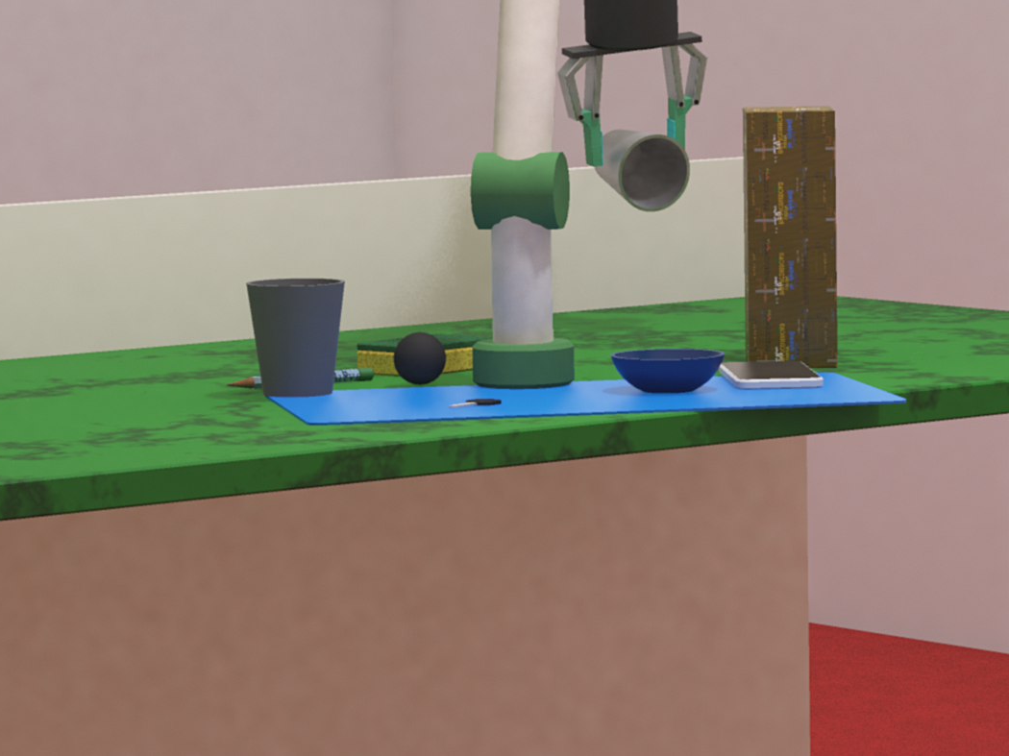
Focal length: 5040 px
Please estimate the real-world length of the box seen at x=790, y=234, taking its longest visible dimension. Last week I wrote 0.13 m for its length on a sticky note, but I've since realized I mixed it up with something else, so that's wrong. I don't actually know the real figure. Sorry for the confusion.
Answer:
about 0.21 m
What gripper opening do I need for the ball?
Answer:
about 0.04 m
